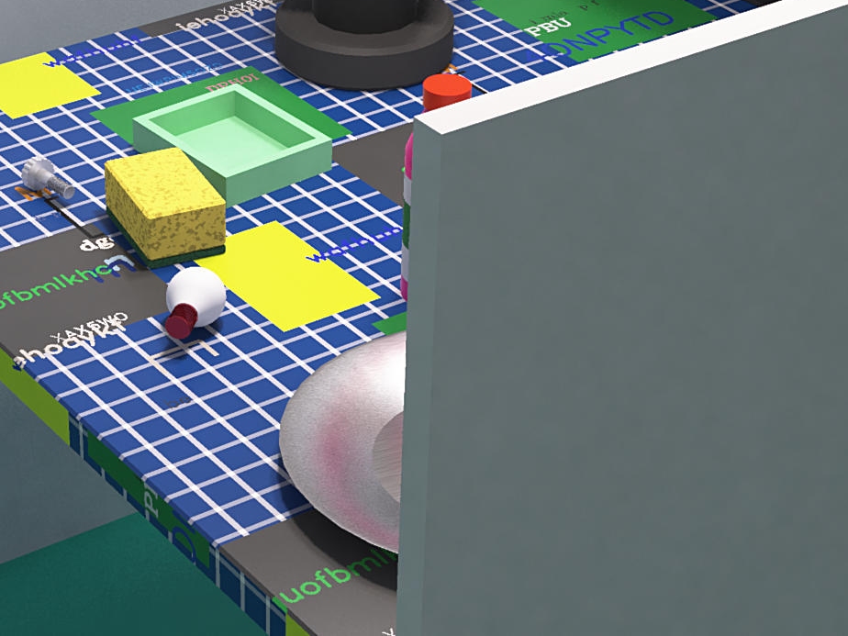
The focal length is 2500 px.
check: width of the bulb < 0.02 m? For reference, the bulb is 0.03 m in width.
Nope.
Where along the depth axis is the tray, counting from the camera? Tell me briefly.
Depth: 1.49 m.
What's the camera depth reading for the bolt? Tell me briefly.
1.43 m from the camera.
